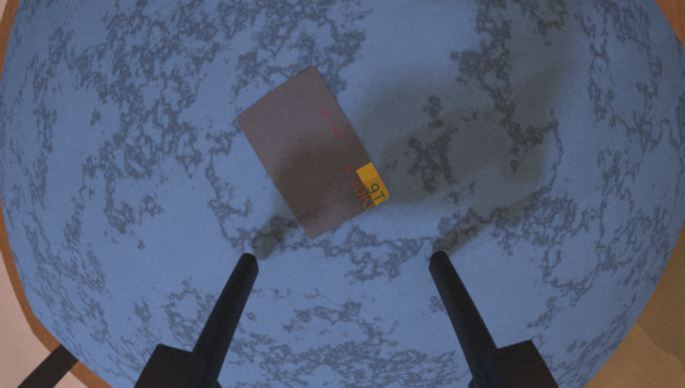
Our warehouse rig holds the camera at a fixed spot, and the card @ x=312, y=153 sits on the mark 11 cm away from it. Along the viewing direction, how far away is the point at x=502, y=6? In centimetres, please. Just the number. 8.8
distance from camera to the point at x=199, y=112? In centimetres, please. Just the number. 10.7
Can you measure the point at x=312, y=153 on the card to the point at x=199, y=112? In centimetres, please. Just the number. 5.8
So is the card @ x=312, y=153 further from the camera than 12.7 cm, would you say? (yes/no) No
